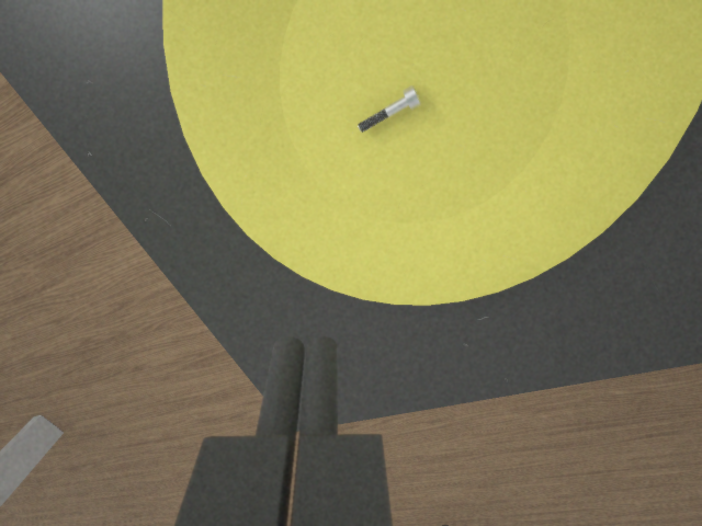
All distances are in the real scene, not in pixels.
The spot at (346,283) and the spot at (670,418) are 174 centimetres apart.
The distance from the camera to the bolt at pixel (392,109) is 19 centimetres.
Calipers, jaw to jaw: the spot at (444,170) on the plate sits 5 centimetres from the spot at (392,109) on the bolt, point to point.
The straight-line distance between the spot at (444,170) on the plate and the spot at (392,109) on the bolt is 5 centimetres.
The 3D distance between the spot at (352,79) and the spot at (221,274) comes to 18 centimetres.
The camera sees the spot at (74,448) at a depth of 204 centimetres.
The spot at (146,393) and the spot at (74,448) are 85 centimetres apart.
